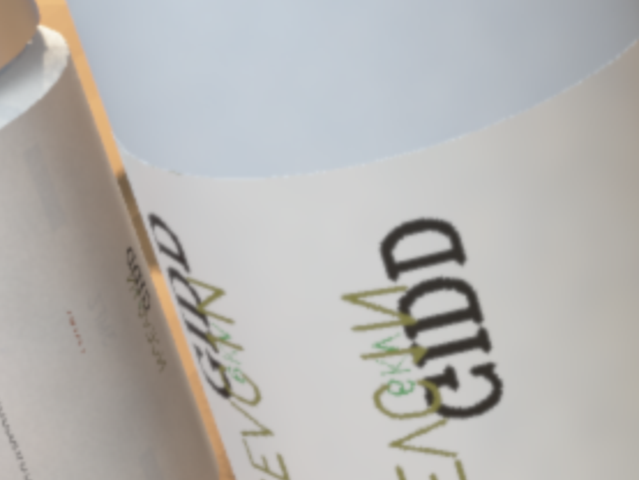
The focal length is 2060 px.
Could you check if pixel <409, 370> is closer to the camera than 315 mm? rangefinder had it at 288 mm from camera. yep
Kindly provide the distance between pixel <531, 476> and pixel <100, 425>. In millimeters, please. 179
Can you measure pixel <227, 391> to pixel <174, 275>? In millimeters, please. 19
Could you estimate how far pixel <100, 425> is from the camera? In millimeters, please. 457
